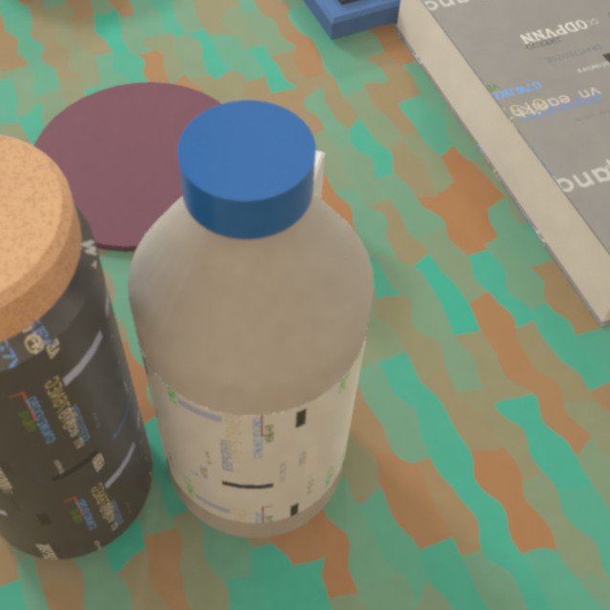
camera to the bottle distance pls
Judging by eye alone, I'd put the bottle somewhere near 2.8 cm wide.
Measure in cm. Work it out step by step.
Physical size ≈ 6.1 cm
Endpoints: (129, 298), (365, 337)
Apparent size = √((365 − 129)² + (337 − 298)²) = 239 px
Focal length ≈ 850 px
Depth = focal length × physical size / apparent size = 850 × 6.1 / 239 = 21.7 cm
